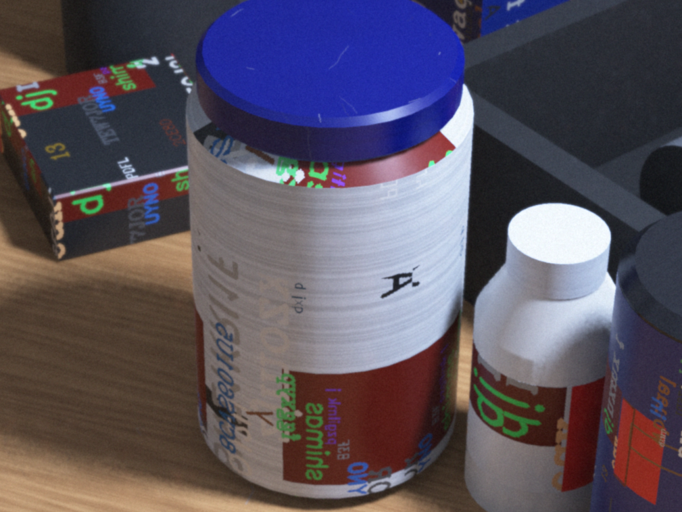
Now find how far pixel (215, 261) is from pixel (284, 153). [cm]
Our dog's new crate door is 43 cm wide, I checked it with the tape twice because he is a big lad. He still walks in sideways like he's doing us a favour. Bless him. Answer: 5.2 cm.
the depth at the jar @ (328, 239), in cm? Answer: 58.4 cm.
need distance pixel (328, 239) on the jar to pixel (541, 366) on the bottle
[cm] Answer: 7.6 cm.
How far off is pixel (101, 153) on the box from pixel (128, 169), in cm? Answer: 1.5 cm.
